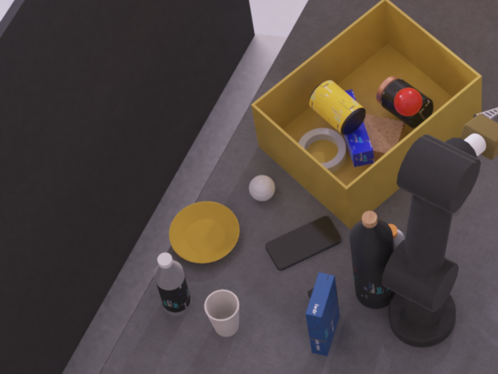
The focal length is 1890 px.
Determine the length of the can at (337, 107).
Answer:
0.4 feet
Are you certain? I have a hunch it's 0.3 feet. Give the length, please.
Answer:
0.4 feet
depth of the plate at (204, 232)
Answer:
13.5 feet
